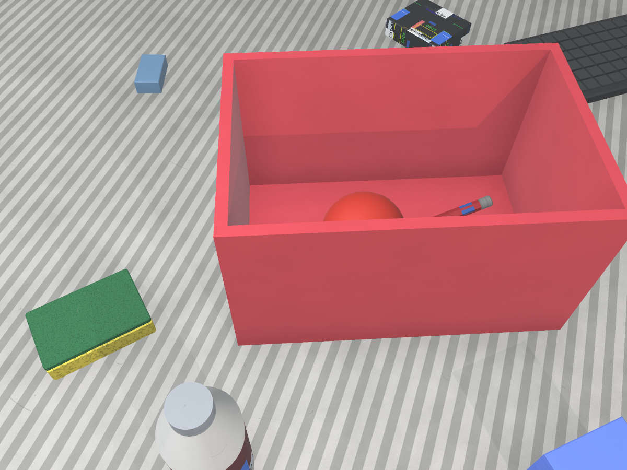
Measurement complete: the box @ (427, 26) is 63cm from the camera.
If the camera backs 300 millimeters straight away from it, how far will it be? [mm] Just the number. 930
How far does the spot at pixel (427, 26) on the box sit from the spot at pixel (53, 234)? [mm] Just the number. 429
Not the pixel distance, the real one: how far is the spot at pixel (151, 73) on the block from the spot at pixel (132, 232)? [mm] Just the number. 188
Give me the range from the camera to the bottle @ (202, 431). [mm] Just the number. 292
